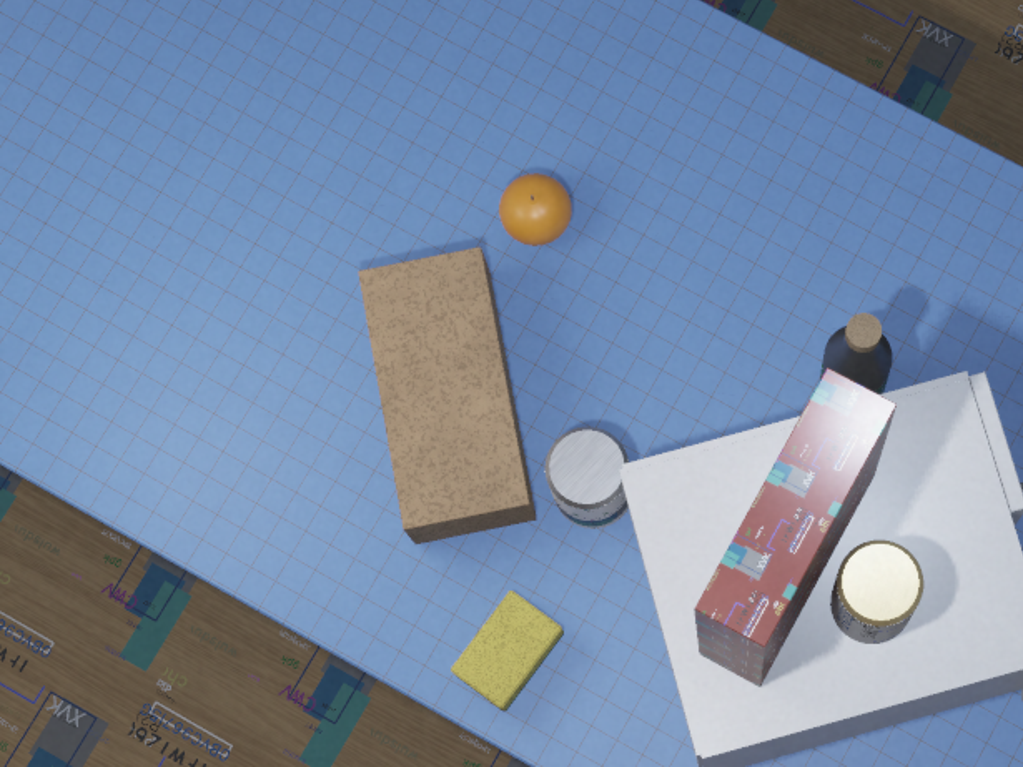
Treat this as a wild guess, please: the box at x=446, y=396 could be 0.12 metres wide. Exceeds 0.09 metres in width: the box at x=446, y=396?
yes

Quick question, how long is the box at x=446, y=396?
approx. 0.25 metres

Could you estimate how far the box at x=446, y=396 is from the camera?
approx. 2.09 metres

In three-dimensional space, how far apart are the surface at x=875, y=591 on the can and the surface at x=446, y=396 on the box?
approx. 0.51 metres

